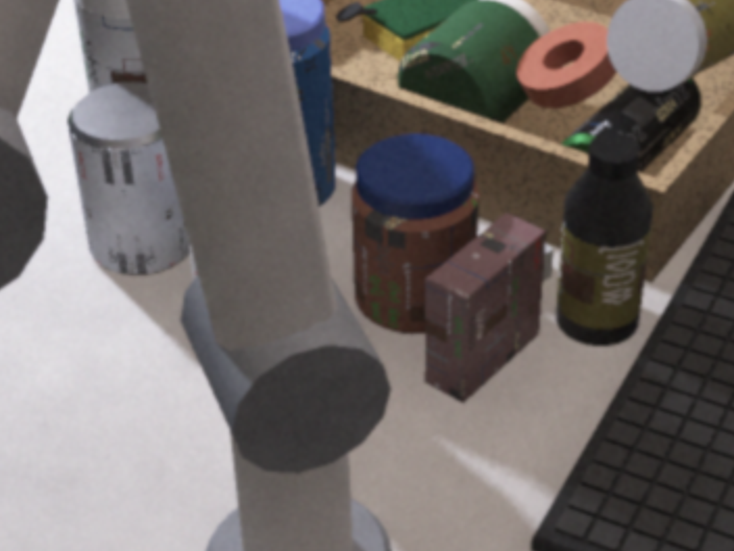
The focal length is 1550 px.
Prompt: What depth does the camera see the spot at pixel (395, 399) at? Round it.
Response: It's roughly 0.95 m from the lens.

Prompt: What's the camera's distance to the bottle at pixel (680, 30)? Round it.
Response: I'd say 1.03 m.

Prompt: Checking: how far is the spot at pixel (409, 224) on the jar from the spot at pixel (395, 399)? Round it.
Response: Around 0.11 m, point to point.

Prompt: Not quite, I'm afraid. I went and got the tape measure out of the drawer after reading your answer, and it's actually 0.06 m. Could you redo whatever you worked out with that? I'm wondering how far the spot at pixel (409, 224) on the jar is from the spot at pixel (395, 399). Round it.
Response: No need to estimate: it's 0.06 m.

